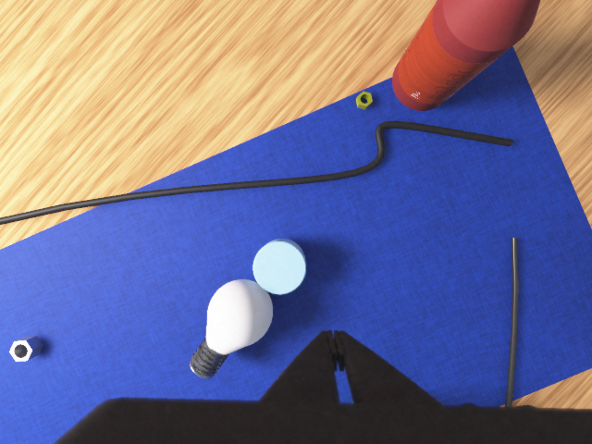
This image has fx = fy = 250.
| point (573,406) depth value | 24.2 centimeters |
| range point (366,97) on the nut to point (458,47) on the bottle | 8.7 centimeters |
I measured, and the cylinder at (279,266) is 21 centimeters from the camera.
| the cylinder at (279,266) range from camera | 21 centimeters |
